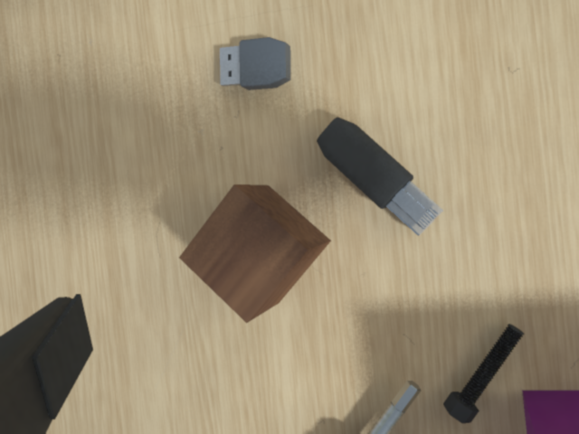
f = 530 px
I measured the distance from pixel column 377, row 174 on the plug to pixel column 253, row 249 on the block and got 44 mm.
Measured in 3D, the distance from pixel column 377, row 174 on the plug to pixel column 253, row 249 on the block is 44 mm.
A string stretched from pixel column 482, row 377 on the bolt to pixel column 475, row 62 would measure 97 mm.
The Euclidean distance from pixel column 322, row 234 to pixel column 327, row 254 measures 7 mm.
